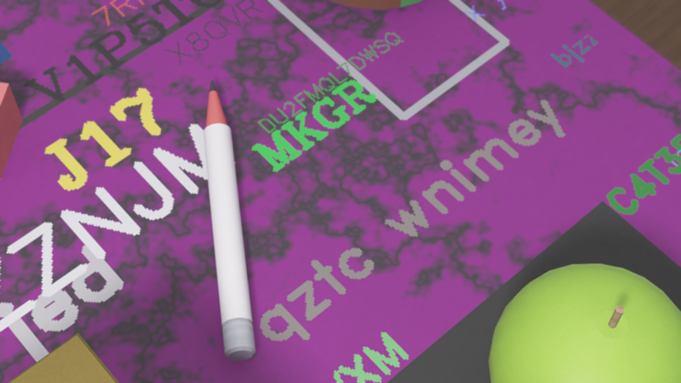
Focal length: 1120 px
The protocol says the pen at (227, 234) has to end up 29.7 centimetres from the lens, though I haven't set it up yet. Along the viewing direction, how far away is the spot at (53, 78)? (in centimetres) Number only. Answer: 45.3
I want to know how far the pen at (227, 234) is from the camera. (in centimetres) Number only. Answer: 40.3
